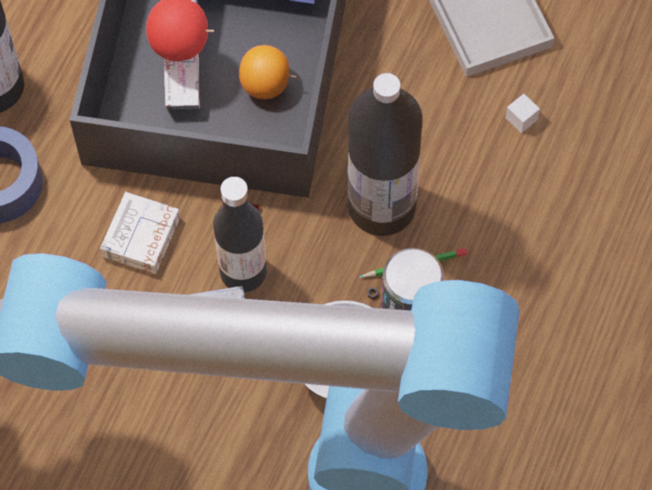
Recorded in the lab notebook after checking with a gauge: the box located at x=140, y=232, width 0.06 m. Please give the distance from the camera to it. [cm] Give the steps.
Physical size ≈ 6.0 cm, as given
Edges: (112, 221), (167, 244)
Apparent size = √((167 − 112)² + (244 − 221)²) = 60 px
Focal length ≈ 1960 px
Distance from the camera = focal length × physical size ÷ apparent size = 1960 × 6.0 ÷ 60 = 196.0 cm
